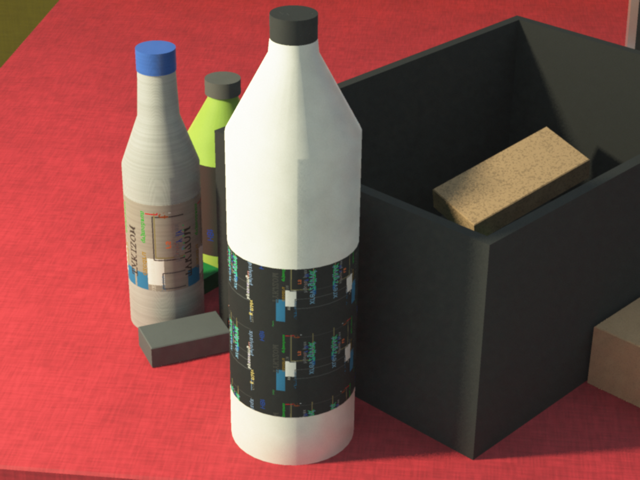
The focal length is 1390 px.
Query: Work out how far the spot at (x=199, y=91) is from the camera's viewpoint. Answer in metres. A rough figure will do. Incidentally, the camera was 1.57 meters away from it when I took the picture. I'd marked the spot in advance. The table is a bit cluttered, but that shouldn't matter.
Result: 1.57 meters
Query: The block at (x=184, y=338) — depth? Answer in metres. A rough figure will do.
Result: 1.07 meters
